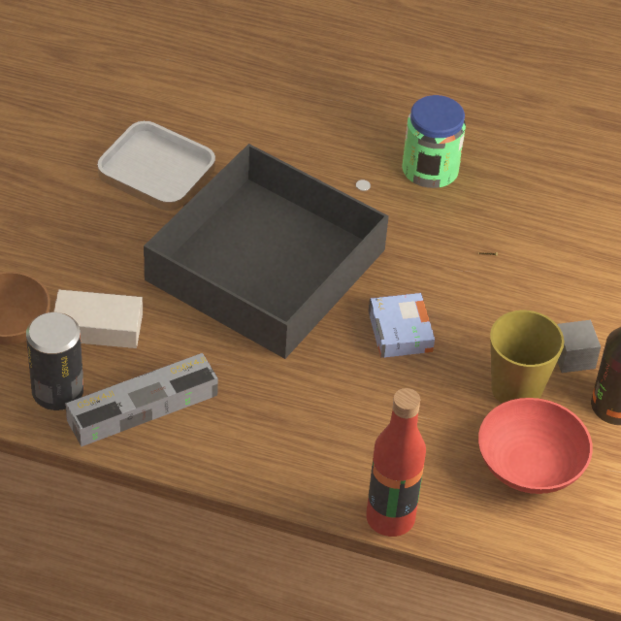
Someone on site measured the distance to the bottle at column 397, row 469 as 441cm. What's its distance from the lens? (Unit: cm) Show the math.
Depth ≈ 441.0 cm, as given
Answer: 441.0 cm
